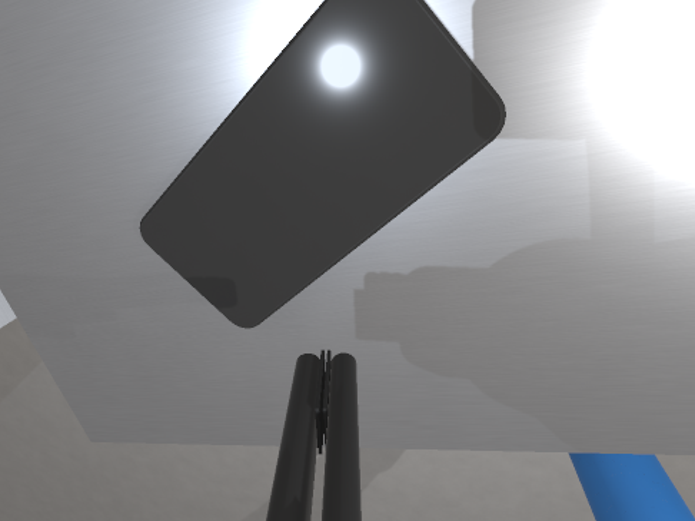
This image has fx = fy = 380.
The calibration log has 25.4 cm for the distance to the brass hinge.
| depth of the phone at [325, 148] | 13.8 cm |
